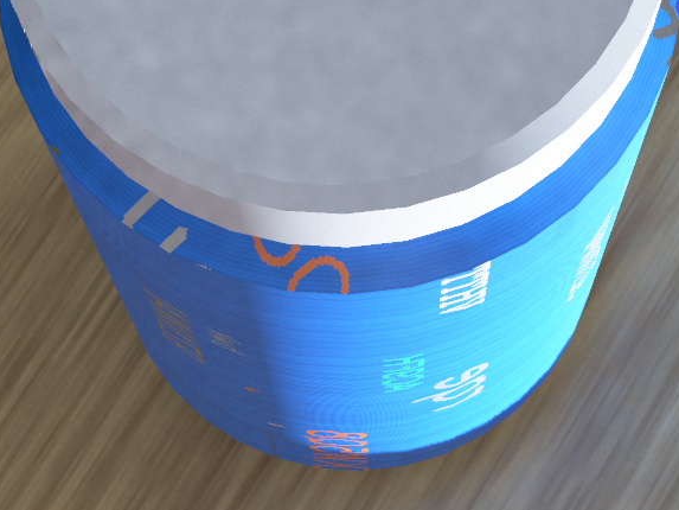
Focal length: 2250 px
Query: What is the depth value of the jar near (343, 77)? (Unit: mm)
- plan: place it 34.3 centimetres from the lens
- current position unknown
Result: 194
